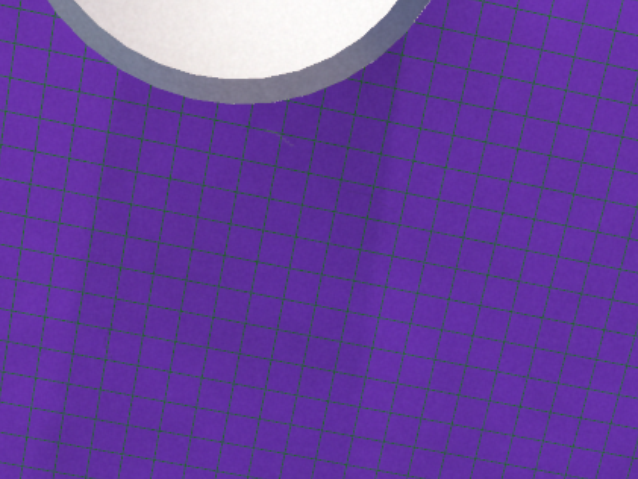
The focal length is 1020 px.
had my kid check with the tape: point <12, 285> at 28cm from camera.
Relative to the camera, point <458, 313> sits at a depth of 28cm.
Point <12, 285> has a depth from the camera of 28cm.
